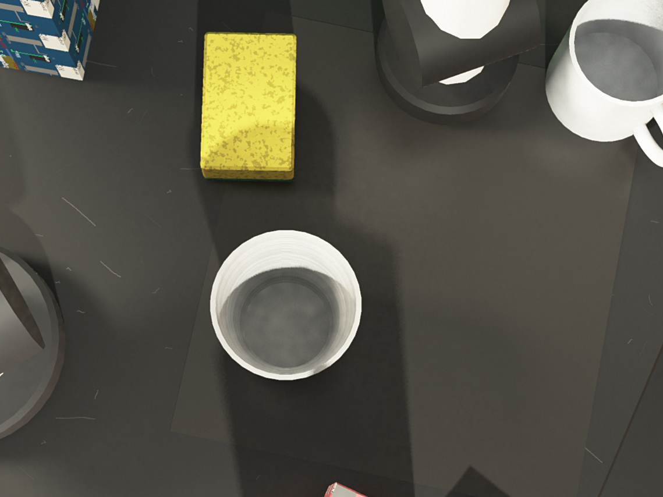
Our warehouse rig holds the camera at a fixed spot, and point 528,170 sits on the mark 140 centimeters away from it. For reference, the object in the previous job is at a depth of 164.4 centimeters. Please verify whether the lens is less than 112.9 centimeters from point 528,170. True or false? False.
